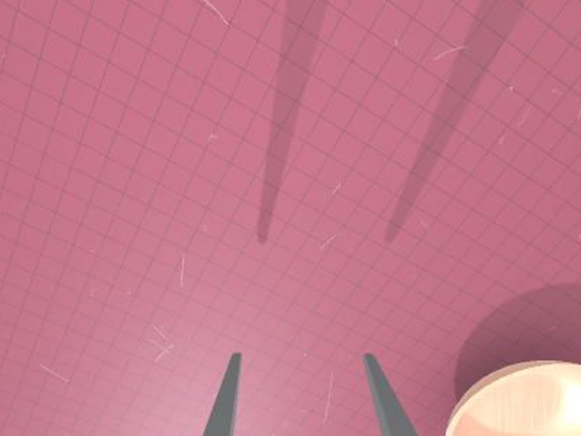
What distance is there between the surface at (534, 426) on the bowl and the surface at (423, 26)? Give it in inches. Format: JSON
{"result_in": 7.9}

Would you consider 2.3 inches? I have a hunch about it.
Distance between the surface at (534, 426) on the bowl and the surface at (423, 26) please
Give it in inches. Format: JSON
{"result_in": 7.9}

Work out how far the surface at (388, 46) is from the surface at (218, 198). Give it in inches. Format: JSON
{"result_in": 3.2}

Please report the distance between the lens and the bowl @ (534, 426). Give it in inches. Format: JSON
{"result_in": 8.1}

